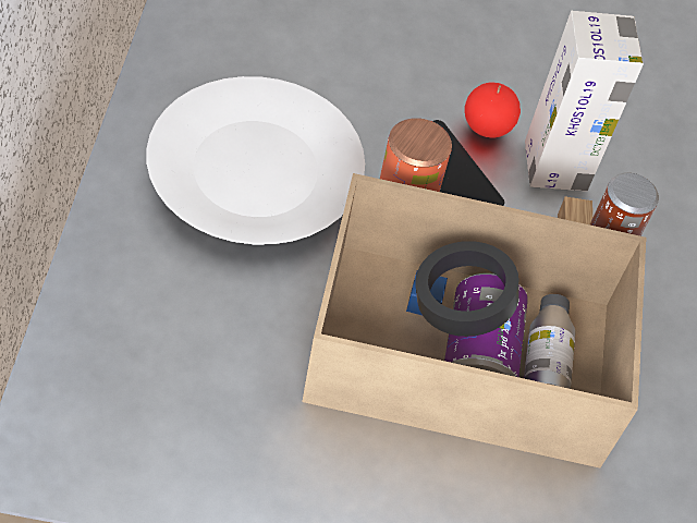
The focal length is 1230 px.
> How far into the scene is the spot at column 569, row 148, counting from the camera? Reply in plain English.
In camera coordinates, the spot at column 569, row 148 has a depth of 135.6 cm.
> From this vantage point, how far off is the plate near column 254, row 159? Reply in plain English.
In camera coordinates, the plate near column 254, row 159 has a depth of 138.1 cm.
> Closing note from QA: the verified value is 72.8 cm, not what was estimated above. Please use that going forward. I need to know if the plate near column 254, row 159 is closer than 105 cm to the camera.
yep
